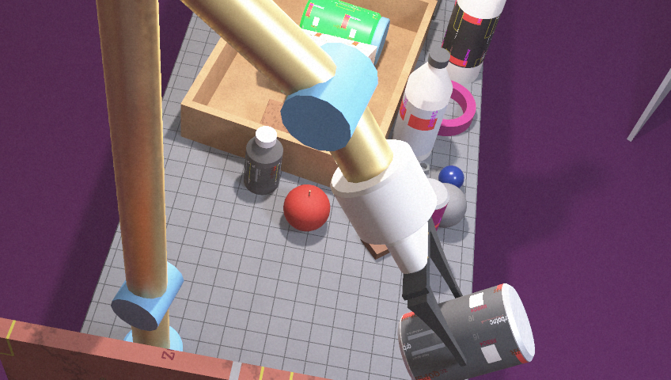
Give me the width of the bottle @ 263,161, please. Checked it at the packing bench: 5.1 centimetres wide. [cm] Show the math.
Actual span ≈ 5.1 cm (given)
No estimate is needed, so the answer is 5.1 cm.
